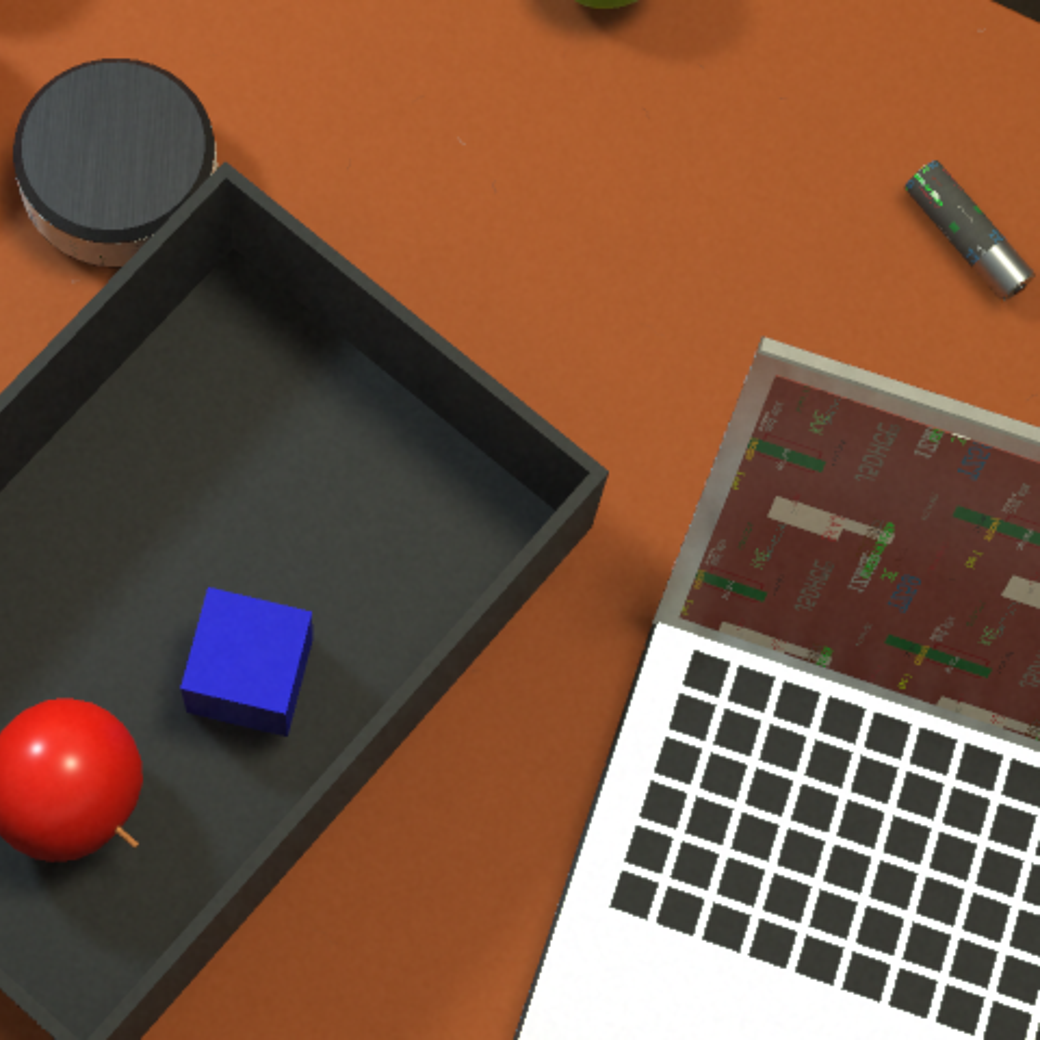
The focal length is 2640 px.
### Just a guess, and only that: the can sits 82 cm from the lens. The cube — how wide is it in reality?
4.4 cm

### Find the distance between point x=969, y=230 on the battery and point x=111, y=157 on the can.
36.3 cm

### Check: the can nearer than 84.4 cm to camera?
no

